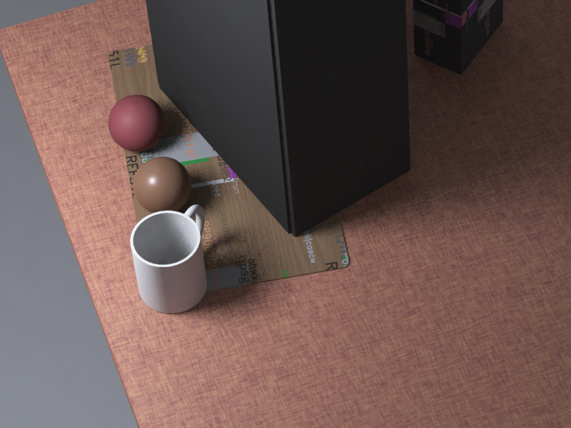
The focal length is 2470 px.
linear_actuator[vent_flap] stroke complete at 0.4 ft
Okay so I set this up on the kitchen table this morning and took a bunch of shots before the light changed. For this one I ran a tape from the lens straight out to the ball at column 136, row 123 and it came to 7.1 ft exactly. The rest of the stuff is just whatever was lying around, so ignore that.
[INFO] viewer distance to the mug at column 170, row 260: 7 ft
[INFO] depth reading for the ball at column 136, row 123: 7.1 ft
